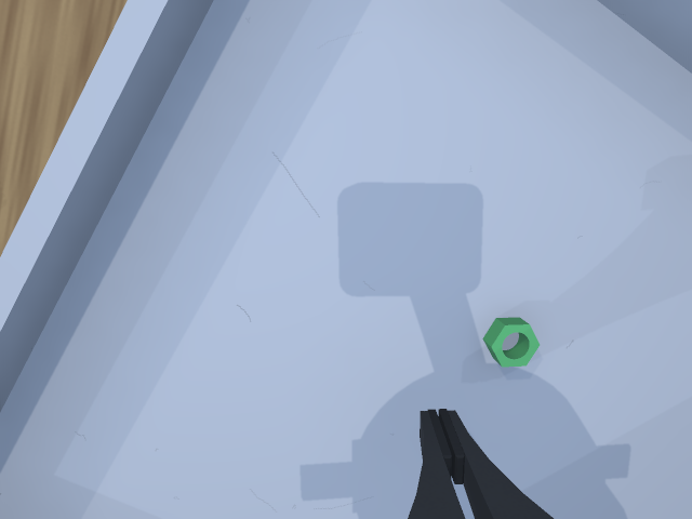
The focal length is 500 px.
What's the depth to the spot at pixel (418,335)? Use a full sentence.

The spot at pixel (418,335) has a depth from the camera of 0.148 meters.

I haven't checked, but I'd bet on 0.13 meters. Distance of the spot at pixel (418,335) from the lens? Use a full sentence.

The spot at pixel (418,335) has a depth from the camera of 0.148 meters.

